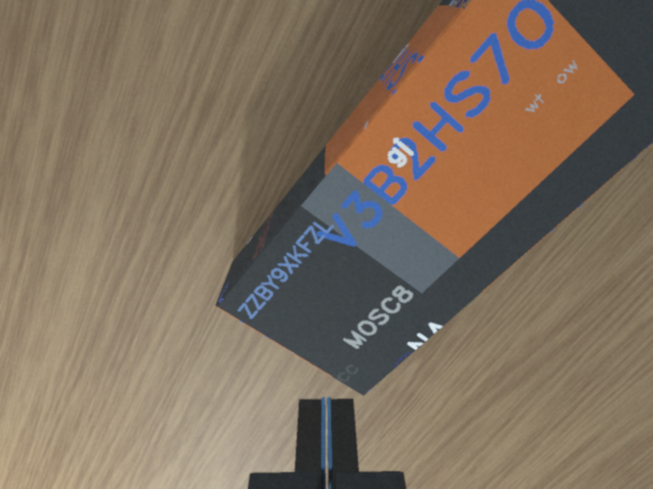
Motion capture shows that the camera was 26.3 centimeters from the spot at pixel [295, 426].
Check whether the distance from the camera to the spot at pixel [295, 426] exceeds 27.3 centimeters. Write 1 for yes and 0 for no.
0
